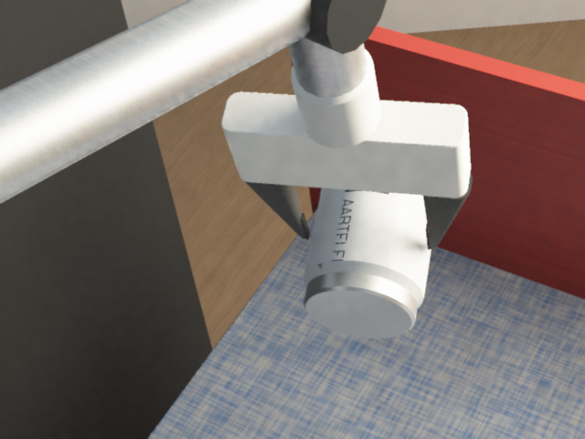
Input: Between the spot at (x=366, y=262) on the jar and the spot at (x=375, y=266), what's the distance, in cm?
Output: Approximately 0.6 cm
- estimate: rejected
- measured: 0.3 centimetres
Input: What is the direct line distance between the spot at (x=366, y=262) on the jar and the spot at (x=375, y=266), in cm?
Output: 0.3 cm
